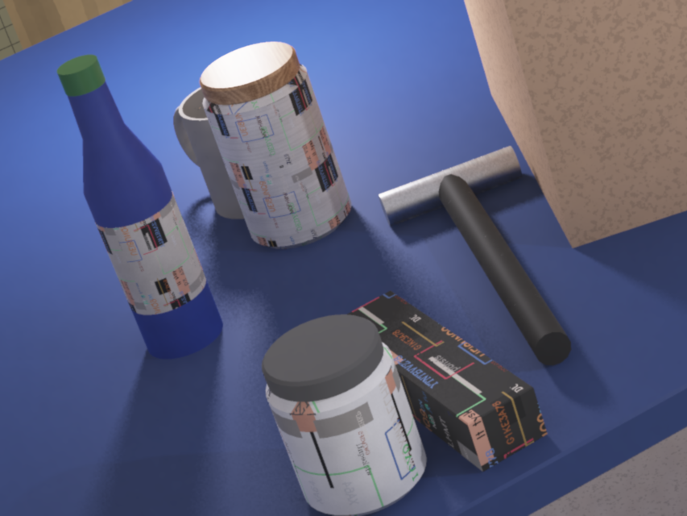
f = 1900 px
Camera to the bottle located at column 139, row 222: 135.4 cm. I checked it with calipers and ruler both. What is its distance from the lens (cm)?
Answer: It's 135.4 cm, as stated.
